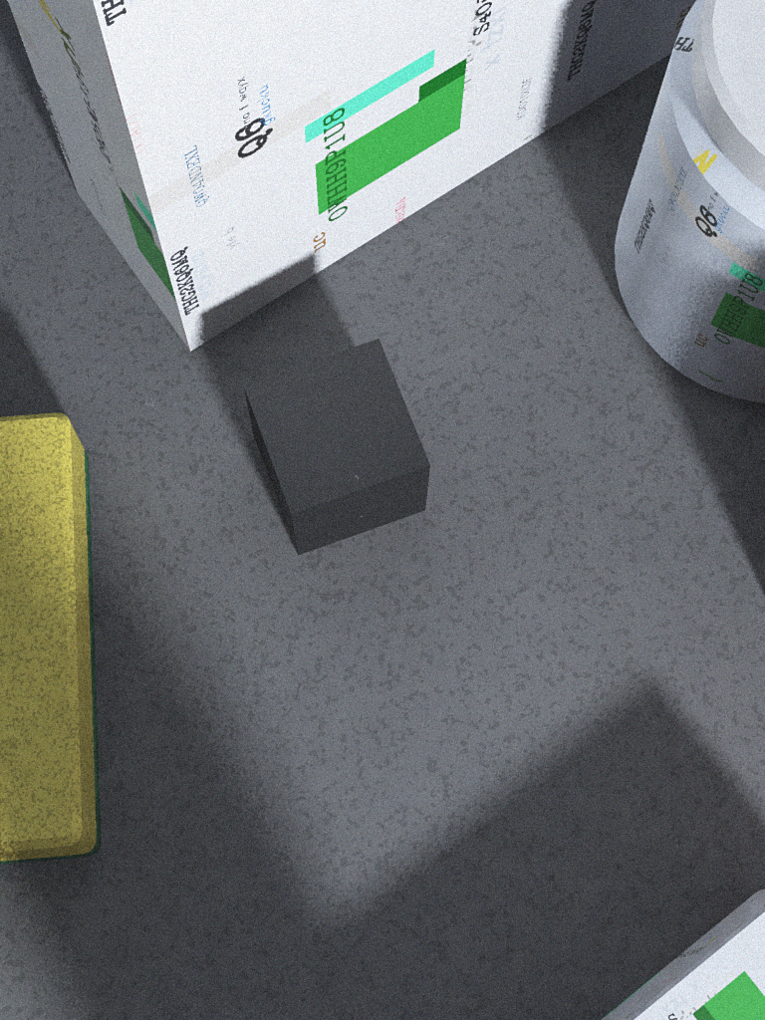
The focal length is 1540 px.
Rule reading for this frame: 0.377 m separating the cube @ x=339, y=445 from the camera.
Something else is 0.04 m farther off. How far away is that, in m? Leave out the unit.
0.417
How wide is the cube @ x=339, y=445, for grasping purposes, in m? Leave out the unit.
0.039
